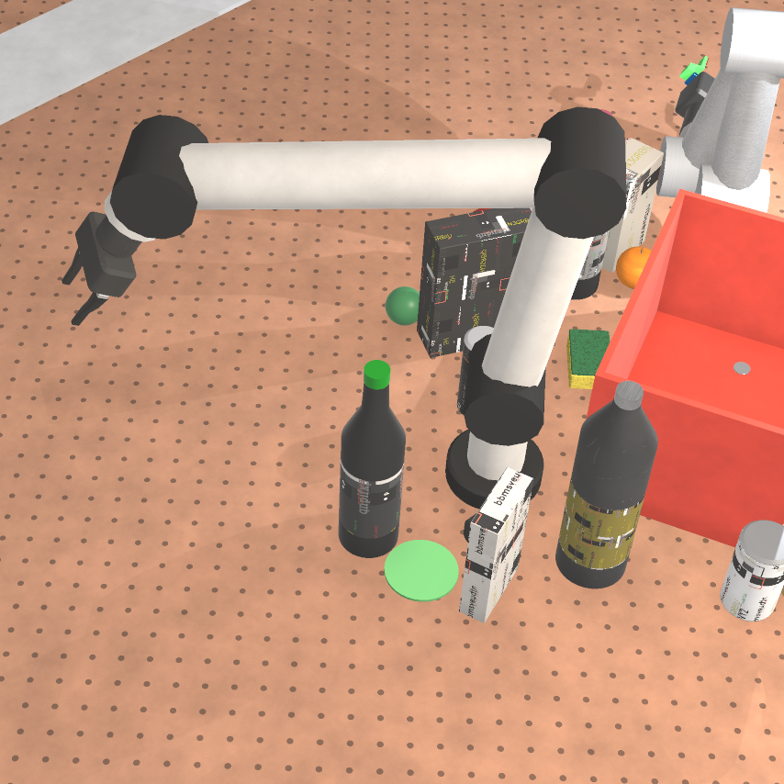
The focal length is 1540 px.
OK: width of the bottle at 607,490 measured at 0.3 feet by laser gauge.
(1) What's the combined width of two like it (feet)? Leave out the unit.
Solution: 0.6
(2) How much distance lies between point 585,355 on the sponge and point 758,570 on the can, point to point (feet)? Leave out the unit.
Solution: 1.5
